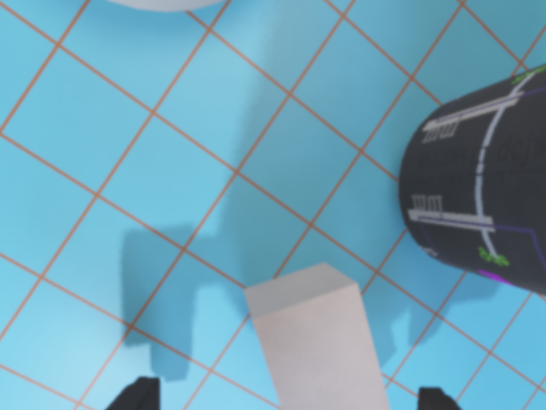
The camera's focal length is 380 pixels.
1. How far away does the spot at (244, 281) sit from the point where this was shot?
13.6 cm.
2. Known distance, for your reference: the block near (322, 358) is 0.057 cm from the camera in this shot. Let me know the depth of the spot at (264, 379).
13.8 cm.
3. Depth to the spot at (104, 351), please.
12.9 cm.
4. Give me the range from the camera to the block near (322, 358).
It looks closer to 10.6 cm, so I'd double-check that 0.057 cm.
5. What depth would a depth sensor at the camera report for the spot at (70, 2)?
12.6 cm.
